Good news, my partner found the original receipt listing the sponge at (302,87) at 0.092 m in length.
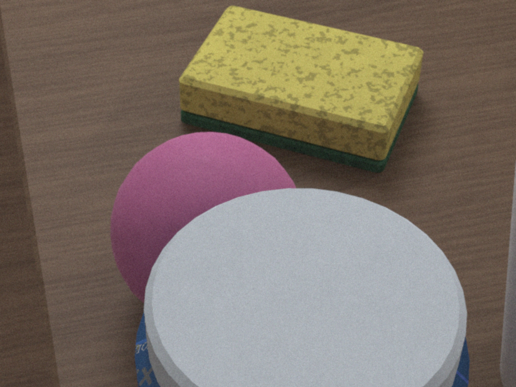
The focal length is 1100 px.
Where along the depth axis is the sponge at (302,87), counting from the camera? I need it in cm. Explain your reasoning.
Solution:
Actual span ≈ 9.2 cm (your figure)
Edges: (194, 57), (408, 112)
Apparent span = √((408 - 194)² + (112 - 57)²) = 221 px
Depth = focal length × actual span / apparent span = 1100 × 9.2 / 221 = 45.8 cm
